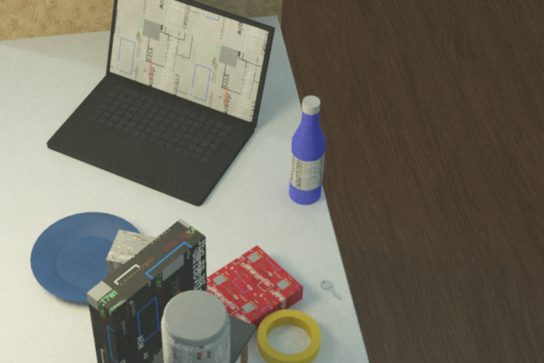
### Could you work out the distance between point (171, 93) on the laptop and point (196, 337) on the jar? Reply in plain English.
Straight-line distance, point (171, 93) on the laptop to point (196, 337) on the jar: 0.93 metres.

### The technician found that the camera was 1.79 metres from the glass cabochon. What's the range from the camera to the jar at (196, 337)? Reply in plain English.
The range from the camera to the jar at (196, 337) is 1.46 metres.

